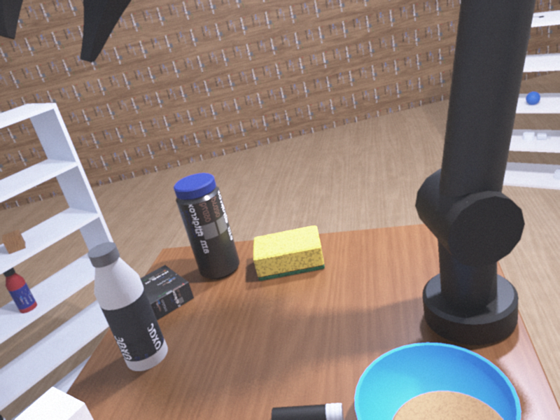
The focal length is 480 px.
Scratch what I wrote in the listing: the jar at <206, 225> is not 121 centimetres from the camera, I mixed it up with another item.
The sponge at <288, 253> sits 65 centimetres from the camera.
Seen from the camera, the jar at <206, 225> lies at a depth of 65 centimetres.
